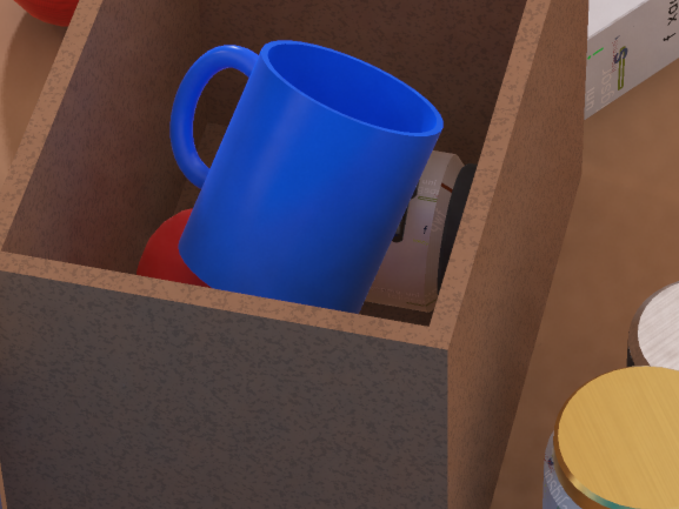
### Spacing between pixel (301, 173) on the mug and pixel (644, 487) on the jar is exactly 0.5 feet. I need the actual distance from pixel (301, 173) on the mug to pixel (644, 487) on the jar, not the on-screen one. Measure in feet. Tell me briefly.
It comes to 0.5 feet.

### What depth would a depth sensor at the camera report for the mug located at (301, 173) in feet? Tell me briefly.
That's 3.9 feet.

